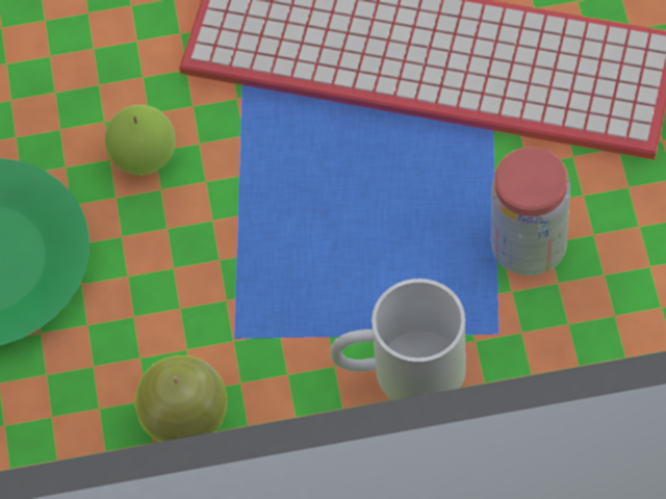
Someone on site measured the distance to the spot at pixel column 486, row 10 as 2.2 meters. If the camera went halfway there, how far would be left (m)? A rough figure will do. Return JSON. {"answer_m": 1.1}
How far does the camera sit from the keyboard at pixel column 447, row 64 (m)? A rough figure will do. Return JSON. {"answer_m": 2.2}
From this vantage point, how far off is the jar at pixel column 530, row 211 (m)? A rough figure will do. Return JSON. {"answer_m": 2}
